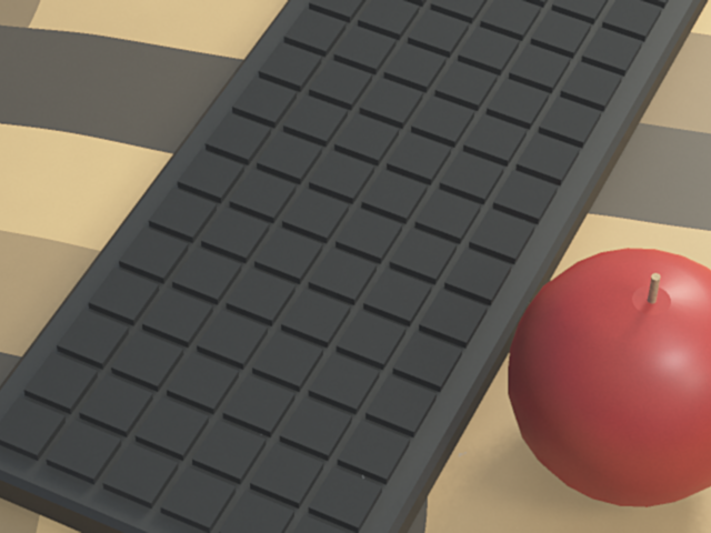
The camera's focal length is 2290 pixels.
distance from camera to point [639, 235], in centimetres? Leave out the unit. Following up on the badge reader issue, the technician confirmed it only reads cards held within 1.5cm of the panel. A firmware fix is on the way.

75.3

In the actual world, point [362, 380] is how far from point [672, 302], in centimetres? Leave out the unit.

10.2

